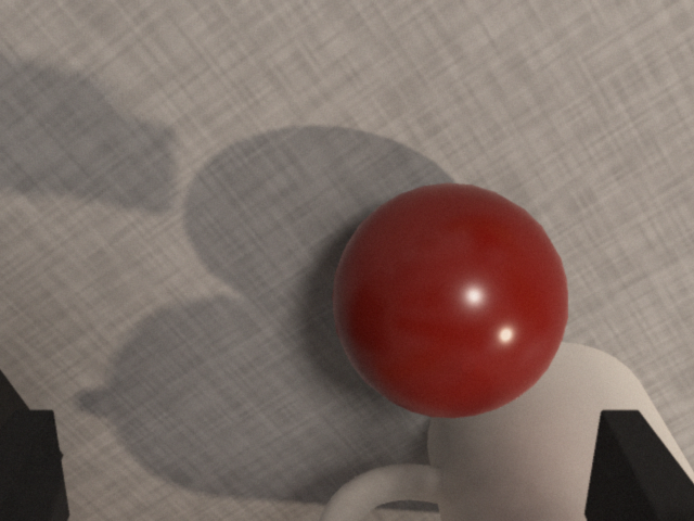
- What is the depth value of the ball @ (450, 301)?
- 0.174 metres
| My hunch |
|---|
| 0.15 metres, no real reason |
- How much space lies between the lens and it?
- 0.174 metres
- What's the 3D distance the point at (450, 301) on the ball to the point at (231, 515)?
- 0.135 metres
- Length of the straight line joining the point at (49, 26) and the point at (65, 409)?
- 0.113 metres
